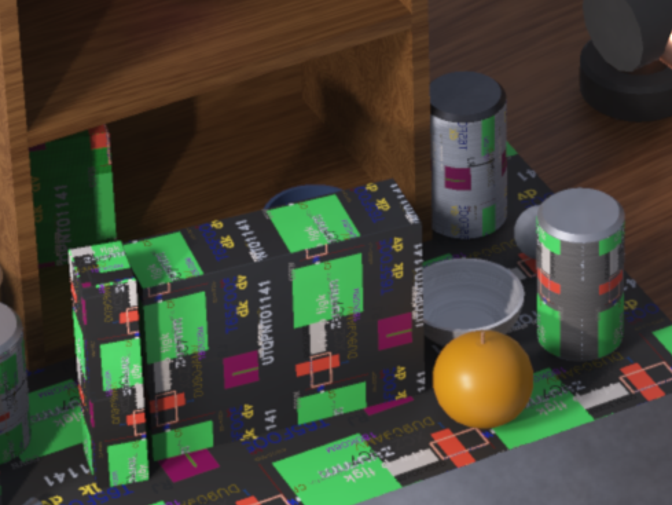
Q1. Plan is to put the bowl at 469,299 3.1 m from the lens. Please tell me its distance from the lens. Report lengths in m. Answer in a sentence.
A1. I'd say 3.77 m.

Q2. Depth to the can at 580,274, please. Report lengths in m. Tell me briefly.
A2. About 3.66 m from the camera.

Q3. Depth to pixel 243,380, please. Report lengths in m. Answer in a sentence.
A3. It's about 3.62 m away.

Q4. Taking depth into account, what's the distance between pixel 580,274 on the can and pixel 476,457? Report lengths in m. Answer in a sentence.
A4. I'd say 0.16 m.

